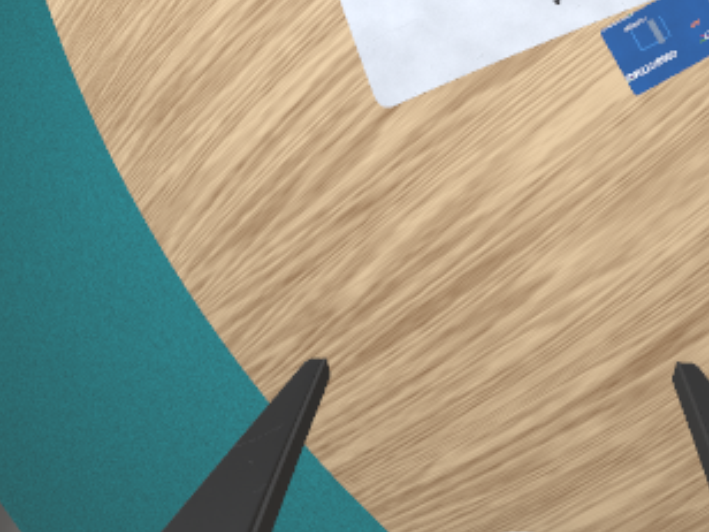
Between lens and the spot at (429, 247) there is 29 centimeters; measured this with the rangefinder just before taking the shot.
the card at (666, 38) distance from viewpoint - 21.2 centimeters
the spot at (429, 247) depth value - 29 centimeters
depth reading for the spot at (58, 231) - 146 centimeters
